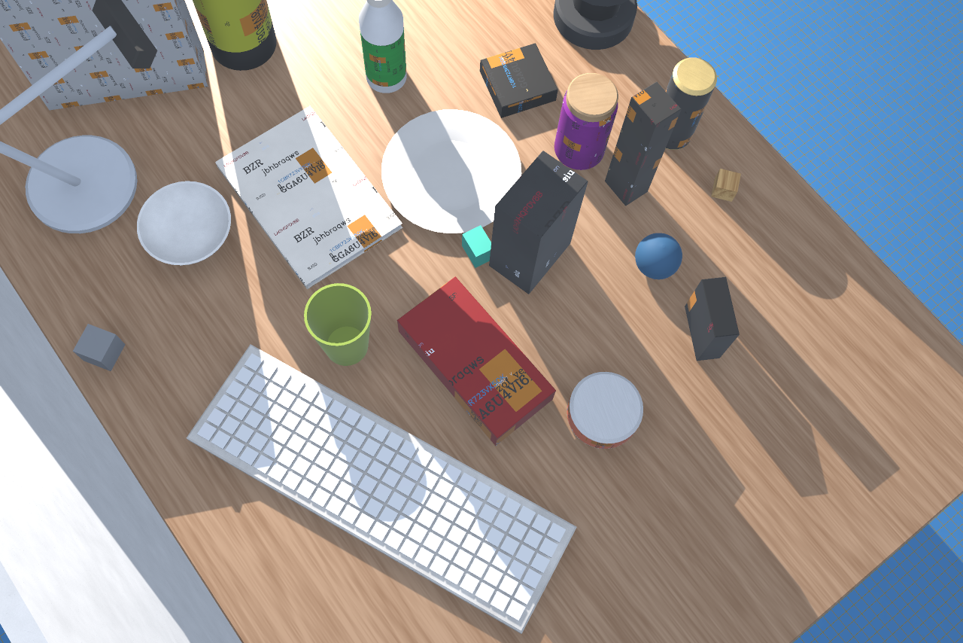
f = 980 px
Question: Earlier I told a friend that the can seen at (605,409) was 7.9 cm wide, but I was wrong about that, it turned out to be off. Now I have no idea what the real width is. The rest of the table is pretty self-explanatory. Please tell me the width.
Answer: around 8.3 cm

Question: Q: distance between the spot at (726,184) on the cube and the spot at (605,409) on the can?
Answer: around 34 cm

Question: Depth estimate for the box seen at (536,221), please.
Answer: around 105.7 cm

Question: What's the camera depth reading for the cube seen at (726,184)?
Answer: around 123.6 cm

